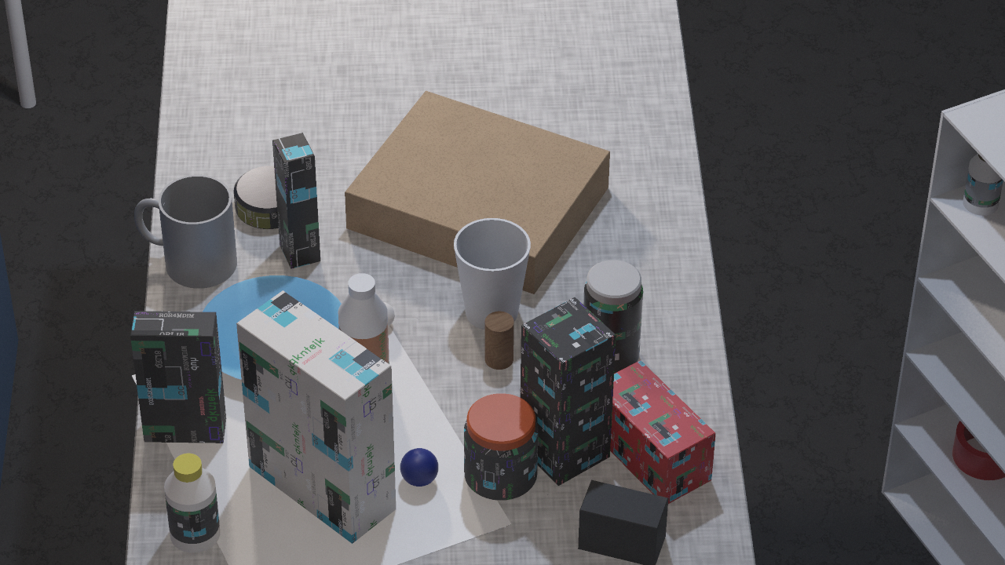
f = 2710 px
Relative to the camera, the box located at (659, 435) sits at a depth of 2.96 m.
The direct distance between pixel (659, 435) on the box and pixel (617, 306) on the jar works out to 0.17 m.
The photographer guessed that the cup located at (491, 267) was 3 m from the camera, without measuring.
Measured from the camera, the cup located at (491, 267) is 3.2 m away.
